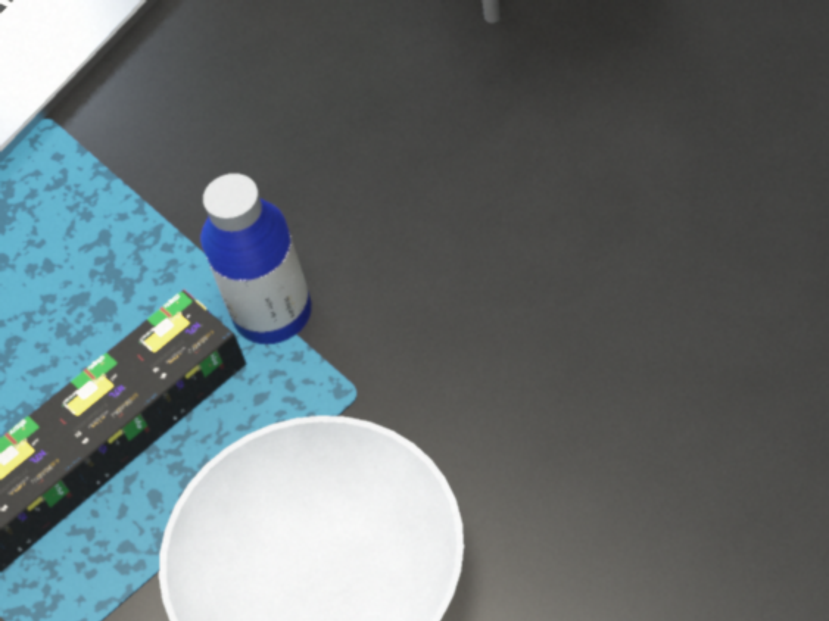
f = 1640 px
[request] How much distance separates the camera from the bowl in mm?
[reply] 912mm
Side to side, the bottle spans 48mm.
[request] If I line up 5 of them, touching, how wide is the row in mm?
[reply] 240mm
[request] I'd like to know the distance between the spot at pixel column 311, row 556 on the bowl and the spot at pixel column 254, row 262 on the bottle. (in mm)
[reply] 169mm
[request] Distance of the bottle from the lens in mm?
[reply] 926mm
